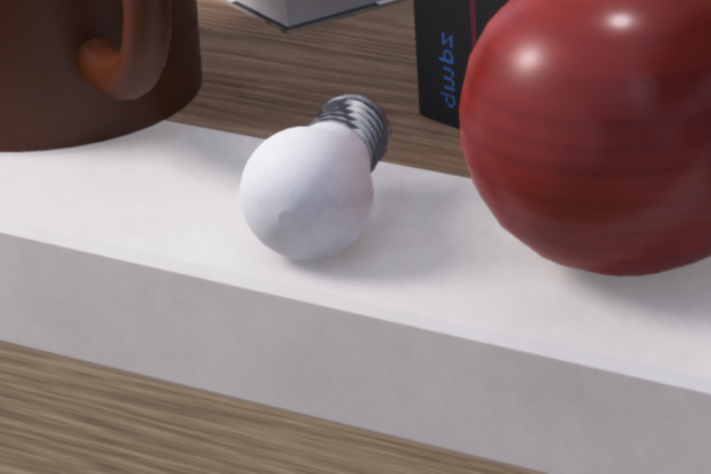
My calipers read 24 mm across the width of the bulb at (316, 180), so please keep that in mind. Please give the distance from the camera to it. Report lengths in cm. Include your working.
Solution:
True span ≈ 2.4 cm (your figure)
Edge pixels: (251, 156), (373, 190)
Span in pixels = √((373 - 251)² + (190 - 156)²) = 127 px
Focal length ≈ 4300 px
Distance from the camera = focal length · true span / span in pixels = 4300 · 2.4 / 127 = 81.3 cm
